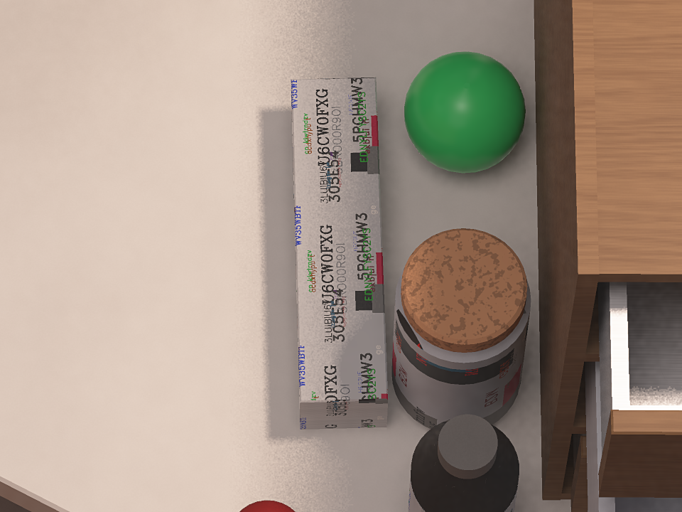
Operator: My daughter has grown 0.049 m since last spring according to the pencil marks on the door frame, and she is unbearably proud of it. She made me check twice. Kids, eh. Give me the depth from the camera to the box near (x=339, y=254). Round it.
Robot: approximately 2.1 m
